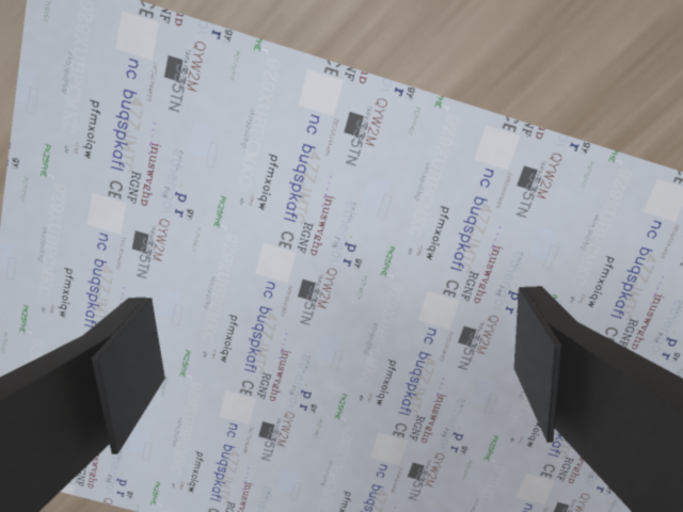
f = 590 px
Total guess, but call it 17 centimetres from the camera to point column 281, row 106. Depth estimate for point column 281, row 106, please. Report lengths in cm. 21.3 centimetres
